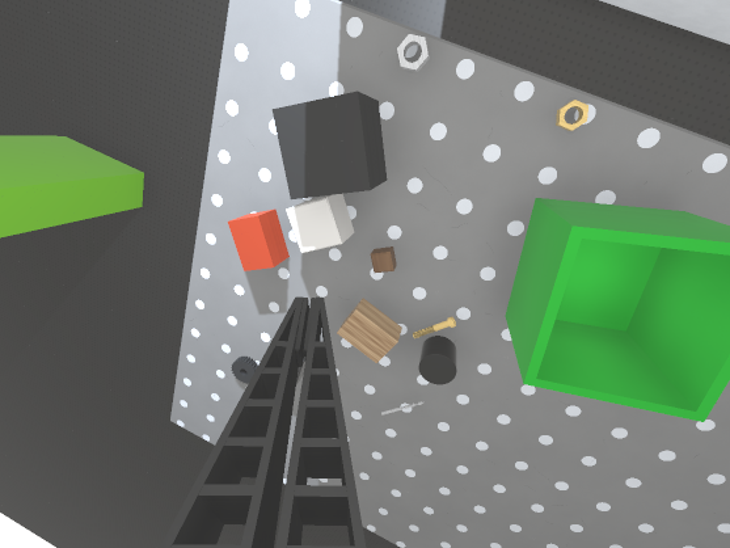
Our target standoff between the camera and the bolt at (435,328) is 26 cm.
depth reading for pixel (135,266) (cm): 155.4
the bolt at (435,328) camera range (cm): 30.3
